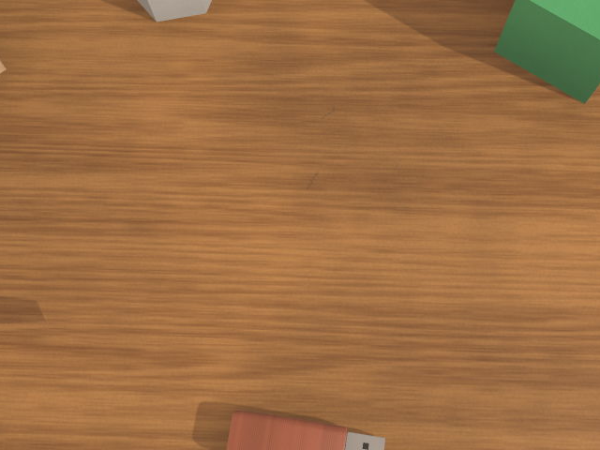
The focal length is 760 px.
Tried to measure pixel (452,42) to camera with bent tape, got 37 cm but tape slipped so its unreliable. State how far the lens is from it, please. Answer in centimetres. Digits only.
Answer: 27.6
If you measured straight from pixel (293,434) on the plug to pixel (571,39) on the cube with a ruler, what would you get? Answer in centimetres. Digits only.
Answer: 15.2
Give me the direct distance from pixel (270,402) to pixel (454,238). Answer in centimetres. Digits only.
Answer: 8.2
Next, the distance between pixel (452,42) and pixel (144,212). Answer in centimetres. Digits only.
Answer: 12.6
